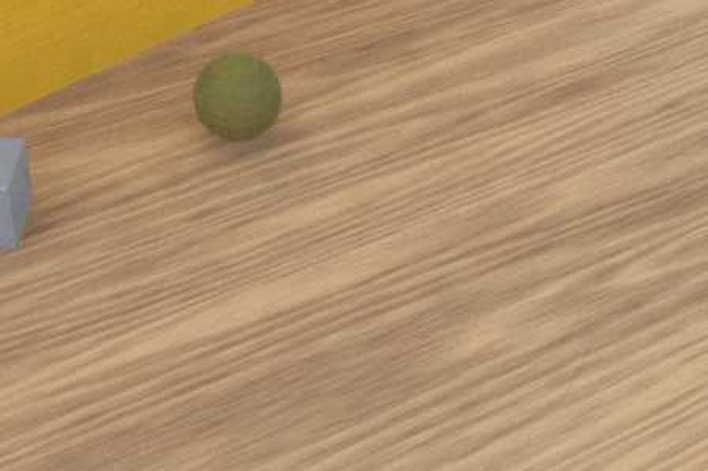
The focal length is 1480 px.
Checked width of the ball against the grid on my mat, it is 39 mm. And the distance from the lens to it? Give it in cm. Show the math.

Real size ≈ 3.9 cm (from the question)
Edges: (193, 96), (282, 96)
Apparent size = 282 - 193 = 89 px
Distance from the camera = focal length × real size / apparent size = 1480 × 3.9 / 89 = 64.9 cm
